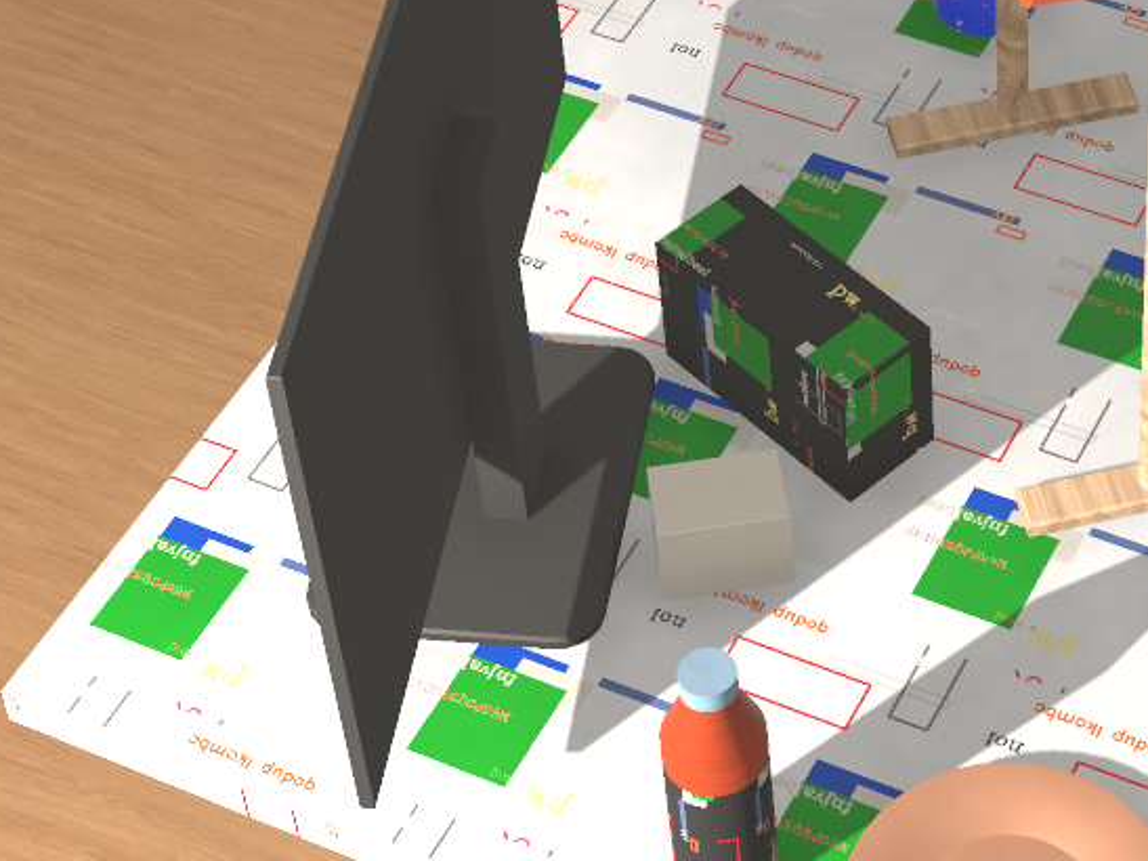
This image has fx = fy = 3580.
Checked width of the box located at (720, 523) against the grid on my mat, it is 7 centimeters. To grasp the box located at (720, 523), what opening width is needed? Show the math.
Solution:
Real size = 7.0 cm (your figure)
Answer: 7.0 cm
